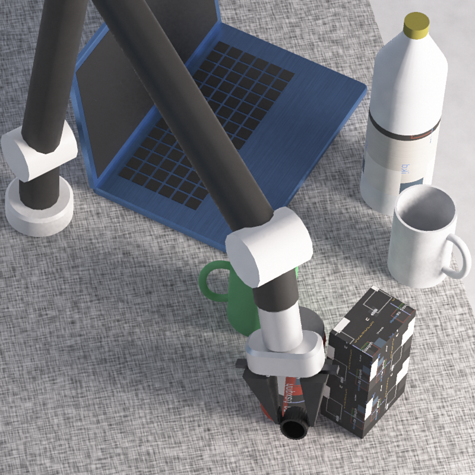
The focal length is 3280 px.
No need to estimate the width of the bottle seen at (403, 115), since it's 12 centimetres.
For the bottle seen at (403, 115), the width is 12 centimetres.
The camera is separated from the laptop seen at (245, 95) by 581 centimetres.
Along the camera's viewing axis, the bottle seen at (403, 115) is 545 centimetres out.
